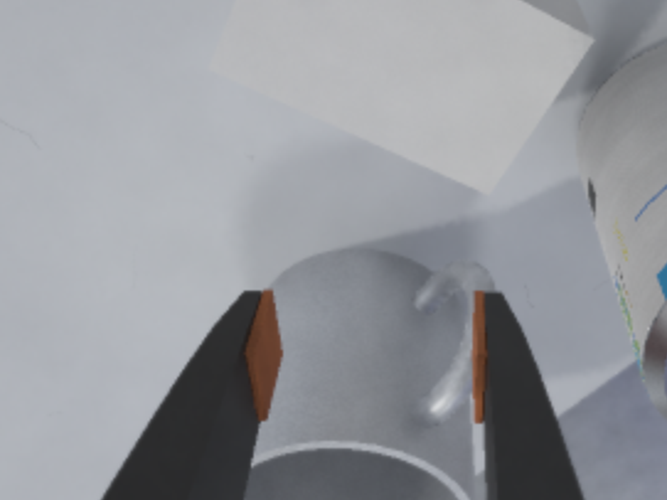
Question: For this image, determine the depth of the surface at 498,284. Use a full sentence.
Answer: Seen from the camera, the surface at 498,284 lies at a depth of 0.306 metres.

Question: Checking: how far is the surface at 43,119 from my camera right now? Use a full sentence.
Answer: The surface at 43,119 has a depth from the camera of 0.281 metres.

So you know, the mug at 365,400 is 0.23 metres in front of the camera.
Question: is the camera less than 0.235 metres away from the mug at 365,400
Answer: yes

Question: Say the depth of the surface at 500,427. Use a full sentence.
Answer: The surface at 500,427 sits 0.111 metres from the camera.

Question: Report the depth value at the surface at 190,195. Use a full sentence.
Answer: In camera coordinates, the surface at 190,195 has a depth of 0.28 metres.

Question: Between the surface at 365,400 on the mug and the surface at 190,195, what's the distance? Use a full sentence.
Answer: The straight-line distance between the surface at 365,400 on the mug and the surface at 190,195 is 0.099 metres.

